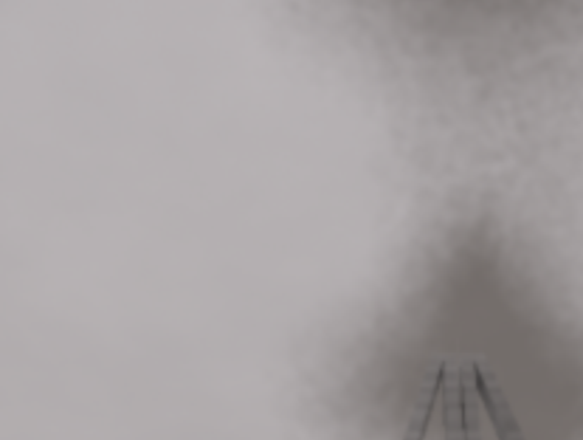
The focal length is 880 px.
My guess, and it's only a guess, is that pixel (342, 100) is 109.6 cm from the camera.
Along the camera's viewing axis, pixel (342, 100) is 19.6 cm out.
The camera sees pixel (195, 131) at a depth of 20.7 cm.
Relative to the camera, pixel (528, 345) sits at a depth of 25.6 cm.
